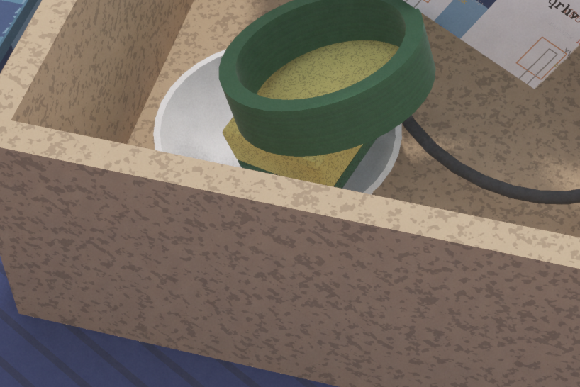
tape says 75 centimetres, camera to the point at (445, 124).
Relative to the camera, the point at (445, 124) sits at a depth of 75 centimetres.
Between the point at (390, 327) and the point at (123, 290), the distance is 13 centimetres.
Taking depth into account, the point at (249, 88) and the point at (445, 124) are 14 centimetres apart.
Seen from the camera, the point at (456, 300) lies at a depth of 56 centimetres.
